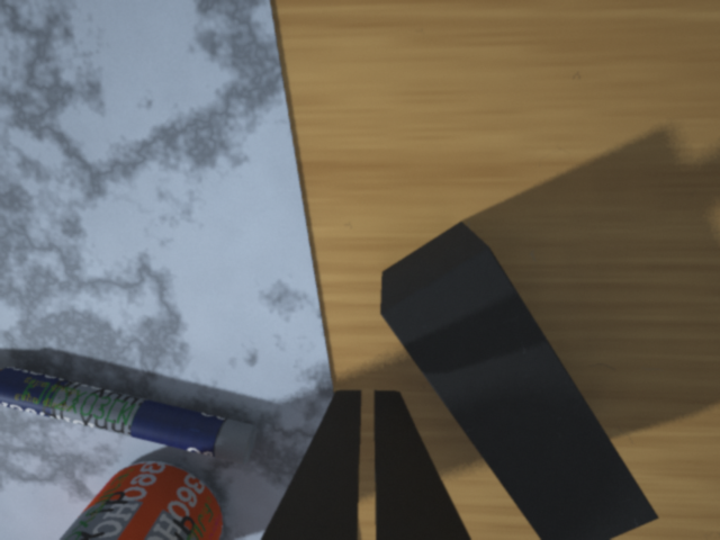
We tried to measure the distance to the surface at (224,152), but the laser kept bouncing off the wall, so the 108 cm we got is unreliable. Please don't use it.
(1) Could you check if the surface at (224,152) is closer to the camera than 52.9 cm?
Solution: Yes.
